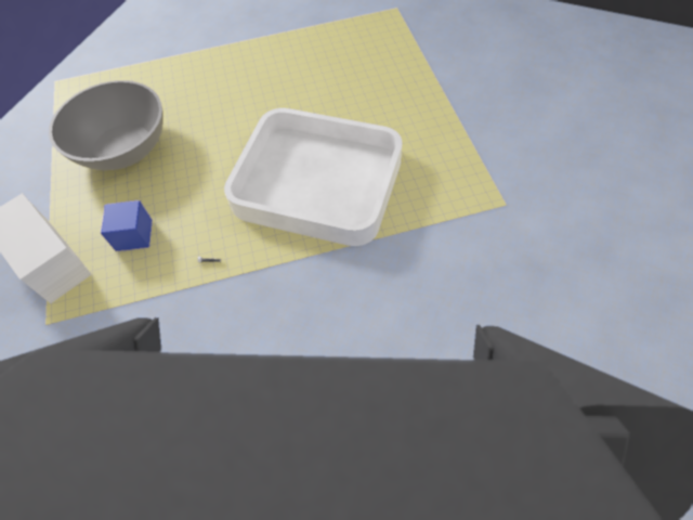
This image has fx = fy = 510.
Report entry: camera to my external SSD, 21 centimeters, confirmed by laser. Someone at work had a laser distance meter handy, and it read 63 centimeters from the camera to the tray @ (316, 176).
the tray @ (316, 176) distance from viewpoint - 63 centimeters
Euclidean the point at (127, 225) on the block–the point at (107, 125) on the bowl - 20.9 centimeters
